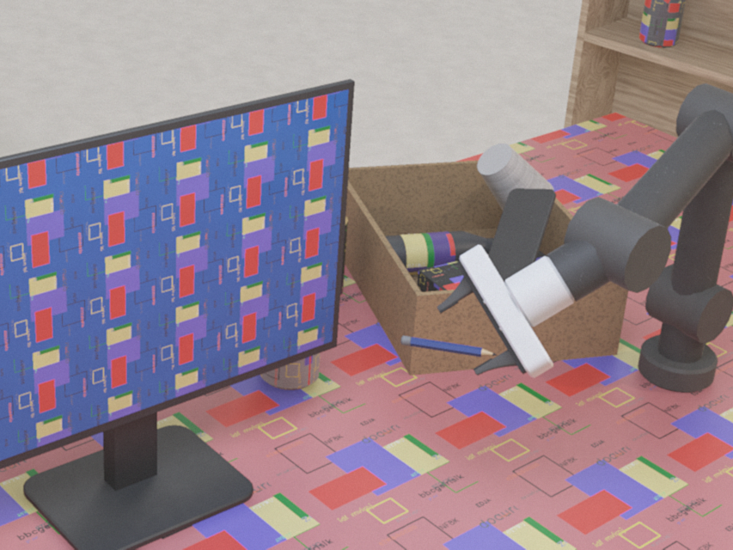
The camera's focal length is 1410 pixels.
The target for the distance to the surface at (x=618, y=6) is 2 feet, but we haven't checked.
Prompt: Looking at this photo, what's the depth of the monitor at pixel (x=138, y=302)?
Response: 5 feet

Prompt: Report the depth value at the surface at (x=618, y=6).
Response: 10 feet

